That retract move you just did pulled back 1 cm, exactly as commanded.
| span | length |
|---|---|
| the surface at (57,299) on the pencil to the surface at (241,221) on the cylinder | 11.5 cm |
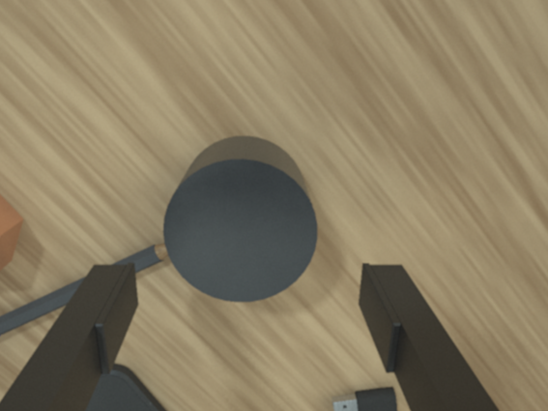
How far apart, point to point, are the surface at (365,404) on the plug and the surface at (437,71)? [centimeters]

17.4 cm.

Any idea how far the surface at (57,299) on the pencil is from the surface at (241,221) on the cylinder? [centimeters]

11.5 cm.

